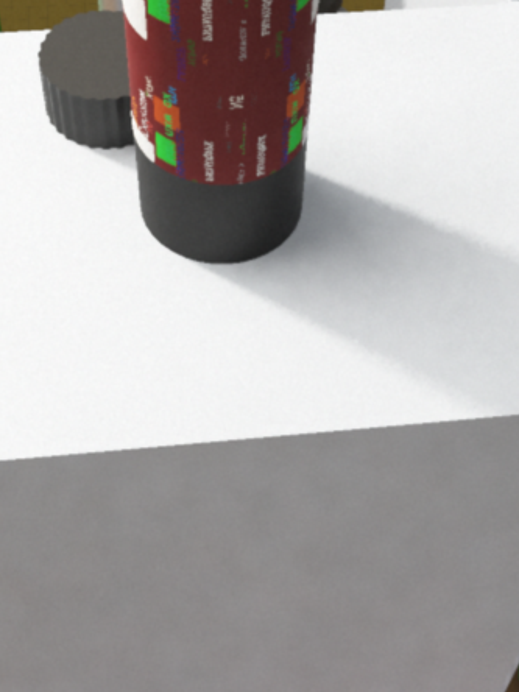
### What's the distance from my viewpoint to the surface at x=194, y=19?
37.6 cm.

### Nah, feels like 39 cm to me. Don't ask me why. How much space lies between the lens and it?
37.6 cm.

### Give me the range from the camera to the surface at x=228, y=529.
46.4 cm.

